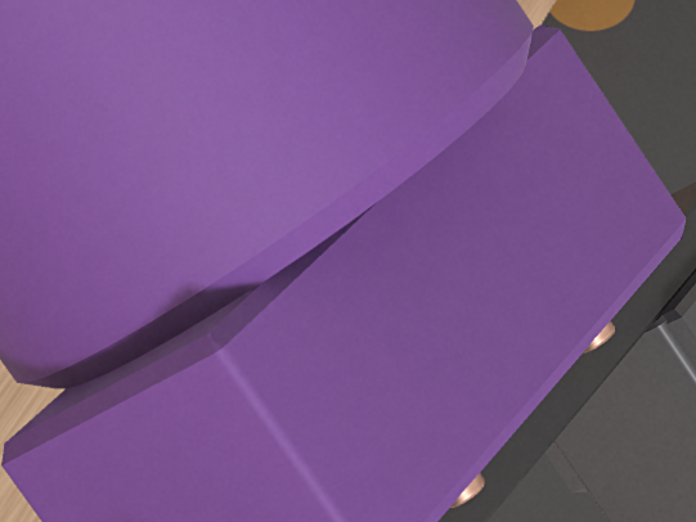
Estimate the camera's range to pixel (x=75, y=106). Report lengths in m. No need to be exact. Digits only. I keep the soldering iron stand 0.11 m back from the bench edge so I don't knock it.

0.29

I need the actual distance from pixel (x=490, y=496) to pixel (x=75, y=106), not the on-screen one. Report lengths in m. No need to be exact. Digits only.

0.06

